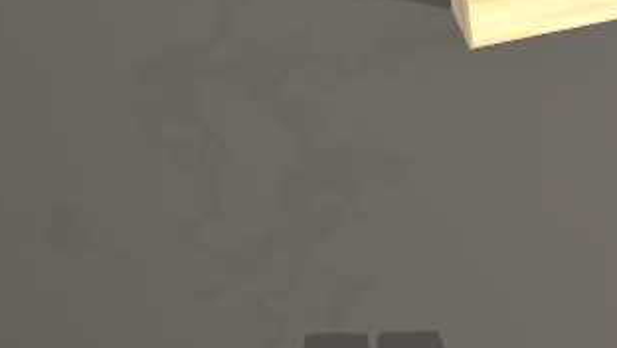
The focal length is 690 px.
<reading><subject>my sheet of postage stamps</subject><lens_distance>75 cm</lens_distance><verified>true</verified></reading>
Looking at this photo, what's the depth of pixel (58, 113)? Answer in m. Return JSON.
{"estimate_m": 0.223}
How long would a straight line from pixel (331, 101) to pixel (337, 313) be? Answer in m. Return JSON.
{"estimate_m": 0.085}
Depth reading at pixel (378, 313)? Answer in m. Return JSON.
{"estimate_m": 0.255}
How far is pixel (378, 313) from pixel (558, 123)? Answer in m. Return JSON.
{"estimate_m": 0.094}
